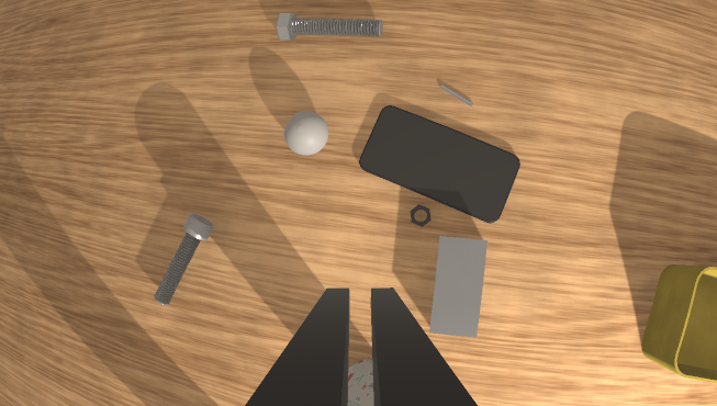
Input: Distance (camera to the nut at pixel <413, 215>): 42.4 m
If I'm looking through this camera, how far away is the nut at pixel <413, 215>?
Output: 42.4 m can't be right. It looks like about 42.4 cm.
